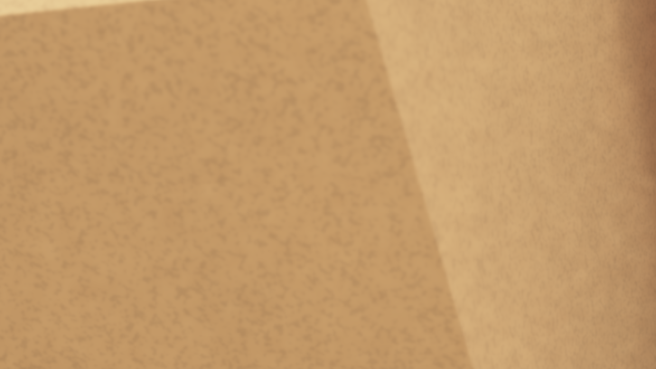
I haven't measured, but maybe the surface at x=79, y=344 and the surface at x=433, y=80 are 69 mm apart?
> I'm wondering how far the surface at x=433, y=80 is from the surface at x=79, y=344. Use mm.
73 mm
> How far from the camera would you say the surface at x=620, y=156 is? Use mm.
382 mm
